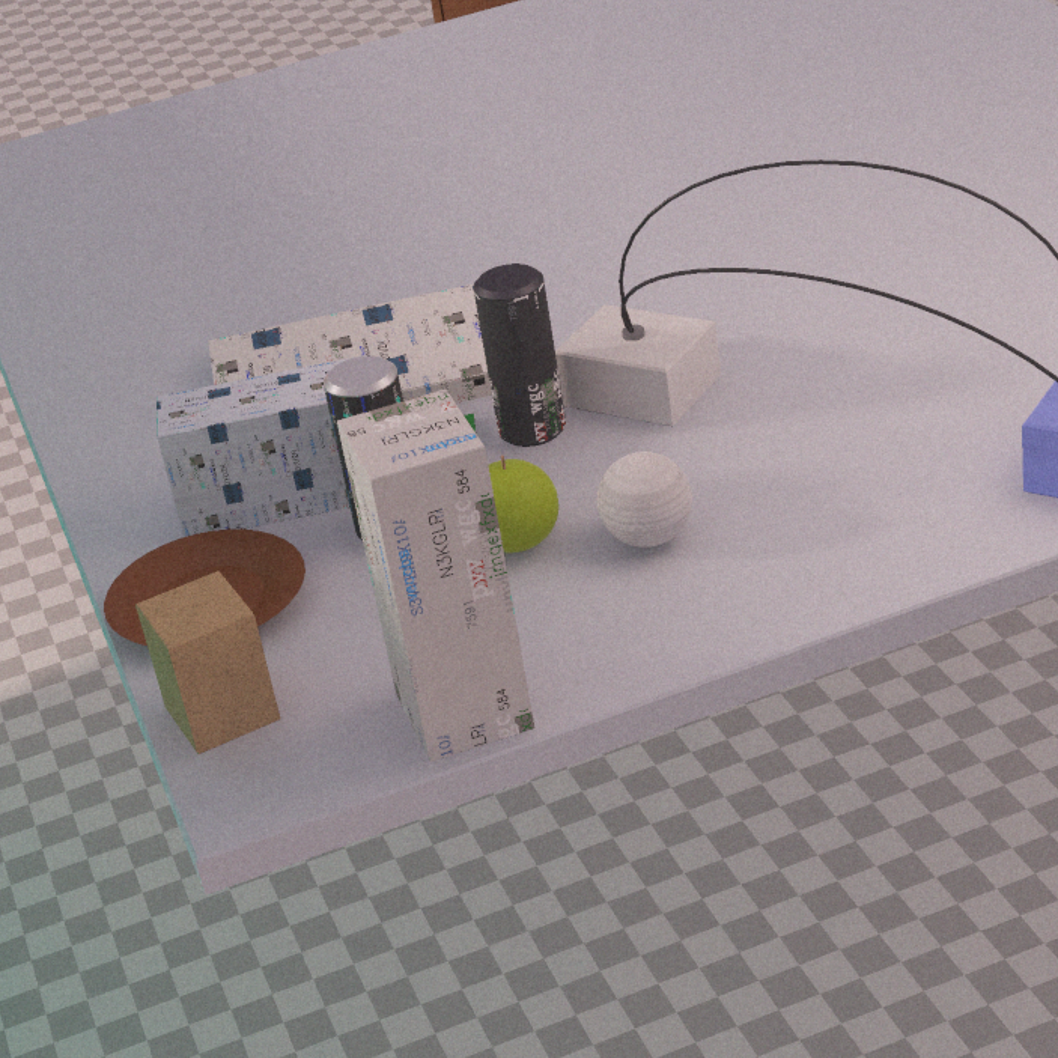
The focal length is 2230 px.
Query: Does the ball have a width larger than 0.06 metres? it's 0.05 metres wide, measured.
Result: No.
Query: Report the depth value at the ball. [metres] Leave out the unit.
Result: 1.17
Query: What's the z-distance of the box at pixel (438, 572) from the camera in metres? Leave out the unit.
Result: 1.02
